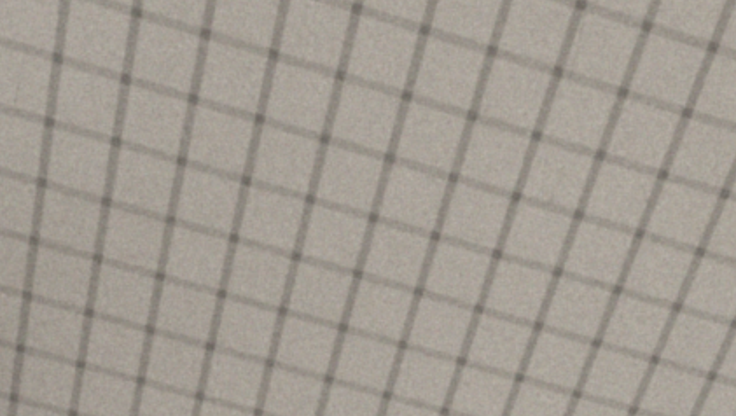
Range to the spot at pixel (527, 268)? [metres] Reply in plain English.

0.19 m from the camera.

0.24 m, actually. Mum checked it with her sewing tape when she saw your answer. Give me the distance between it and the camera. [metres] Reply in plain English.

That's 0.24 m.

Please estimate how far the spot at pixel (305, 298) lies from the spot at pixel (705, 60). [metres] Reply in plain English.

I get 0.13 m.

